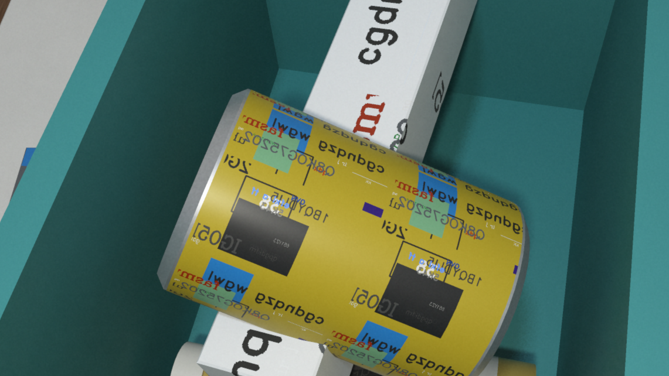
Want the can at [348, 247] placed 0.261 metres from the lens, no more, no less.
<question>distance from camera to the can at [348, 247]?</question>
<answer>0.273 metres</answer>
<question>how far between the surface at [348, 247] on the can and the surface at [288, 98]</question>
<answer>0.24 metres</answer>
